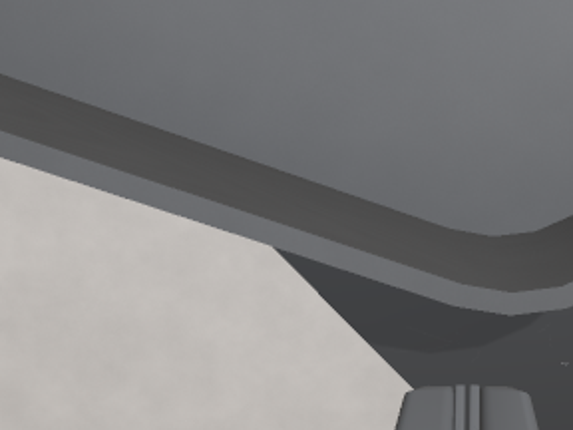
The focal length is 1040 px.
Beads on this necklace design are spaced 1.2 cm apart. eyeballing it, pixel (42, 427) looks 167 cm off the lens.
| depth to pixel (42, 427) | 134 cm |
